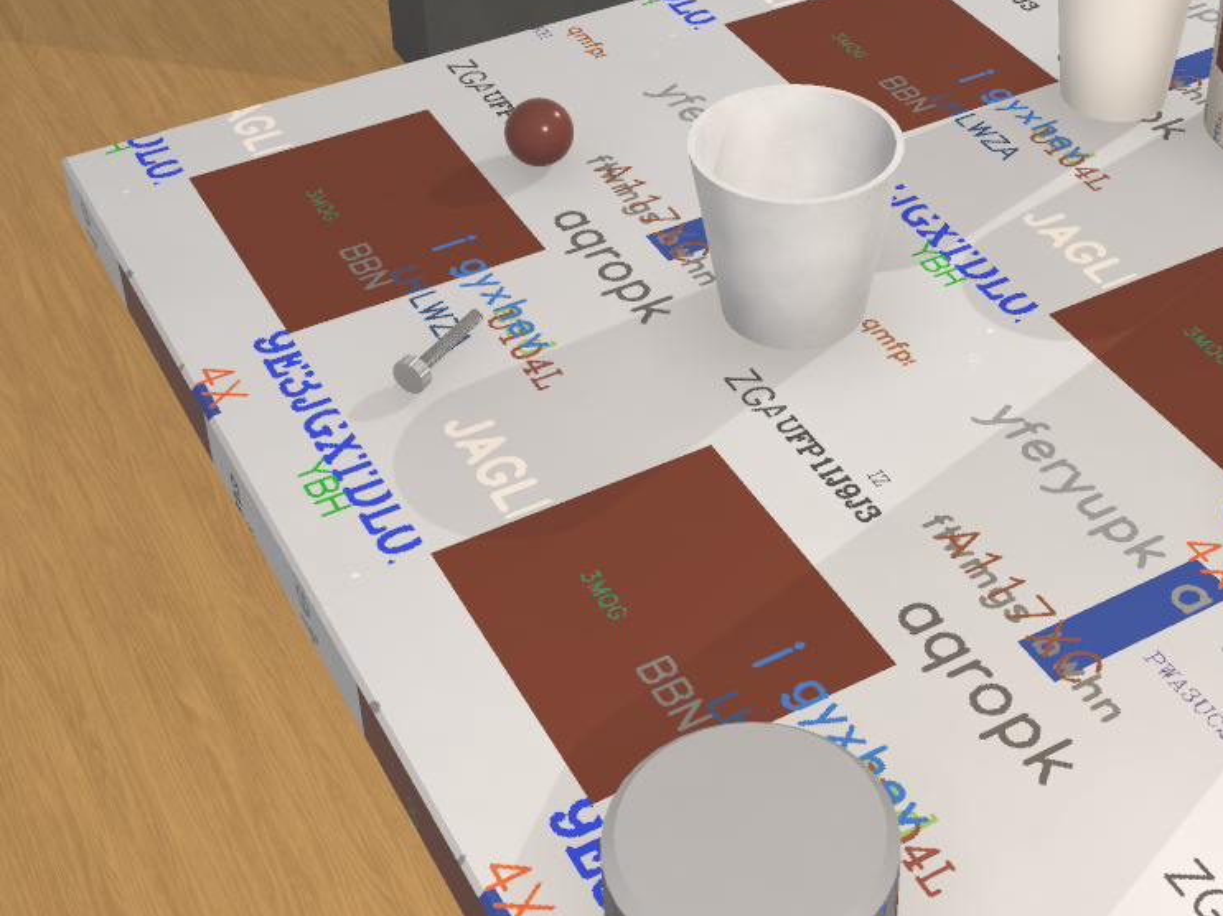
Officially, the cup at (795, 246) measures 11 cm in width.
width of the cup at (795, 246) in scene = 11 cm
